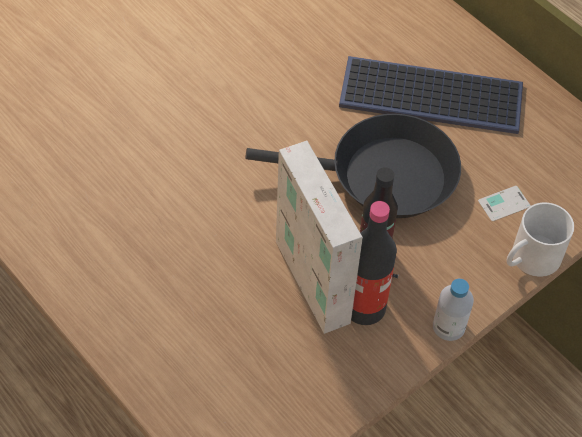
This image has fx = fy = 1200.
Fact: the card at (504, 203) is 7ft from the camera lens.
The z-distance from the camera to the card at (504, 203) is 7ft.
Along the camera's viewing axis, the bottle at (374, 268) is 6ft out.
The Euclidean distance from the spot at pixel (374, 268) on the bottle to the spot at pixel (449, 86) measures 2ft.
